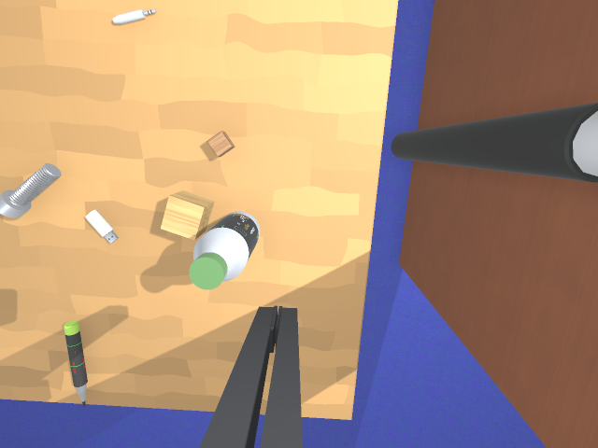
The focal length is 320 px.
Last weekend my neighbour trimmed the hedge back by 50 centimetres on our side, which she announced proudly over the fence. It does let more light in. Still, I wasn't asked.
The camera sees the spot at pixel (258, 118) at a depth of 37.3 centimetres.
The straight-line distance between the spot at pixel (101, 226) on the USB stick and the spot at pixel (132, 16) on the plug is 24.6 centimetres.
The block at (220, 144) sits 36.1 centimetres from the camera.
